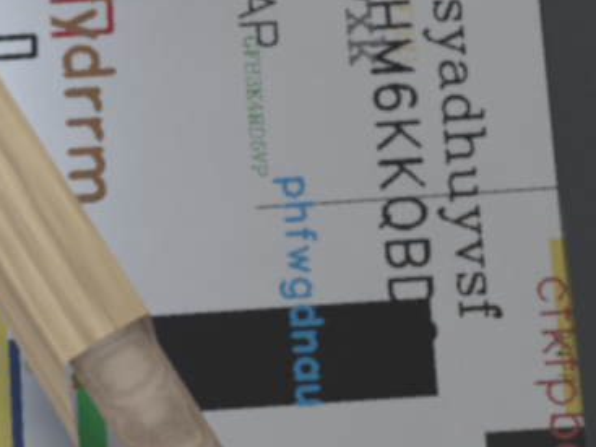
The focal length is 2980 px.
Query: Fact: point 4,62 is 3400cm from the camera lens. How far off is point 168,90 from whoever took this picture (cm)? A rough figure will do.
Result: 131cm
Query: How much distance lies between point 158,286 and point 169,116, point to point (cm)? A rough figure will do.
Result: 8cm
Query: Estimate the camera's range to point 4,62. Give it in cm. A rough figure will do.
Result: About 132cm, going by the photo. Is 3400cm a typo?
